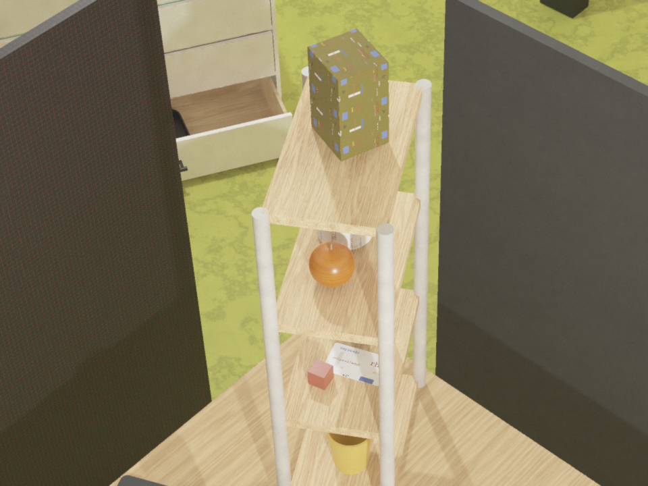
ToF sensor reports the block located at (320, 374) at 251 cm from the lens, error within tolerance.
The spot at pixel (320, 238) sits 243 cm from the camera.
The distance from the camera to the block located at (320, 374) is 251 cm.
